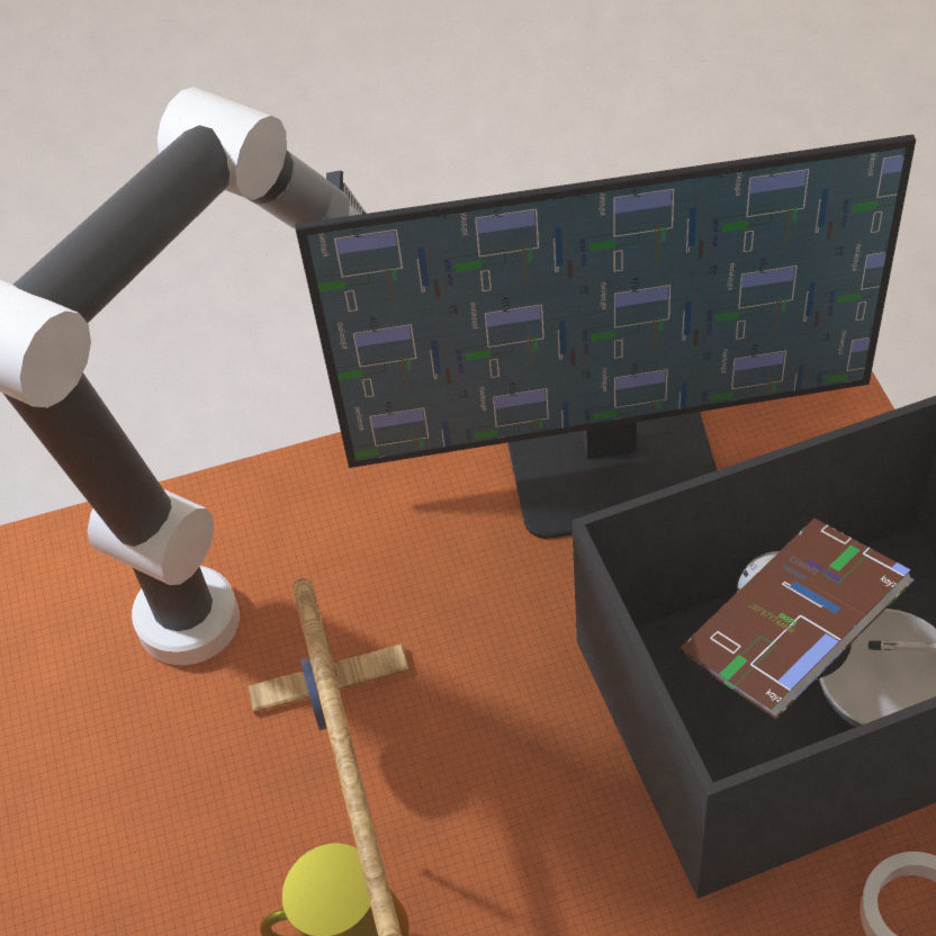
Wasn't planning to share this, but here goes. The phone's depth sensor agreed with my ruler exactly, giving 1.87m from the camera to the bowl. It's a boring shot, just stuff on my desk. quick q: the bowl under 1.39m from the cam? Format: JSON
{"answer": false}

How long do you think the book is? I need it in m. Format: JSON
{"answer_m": 0.2}

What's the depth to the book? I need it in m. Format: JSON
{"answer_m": 1.66}

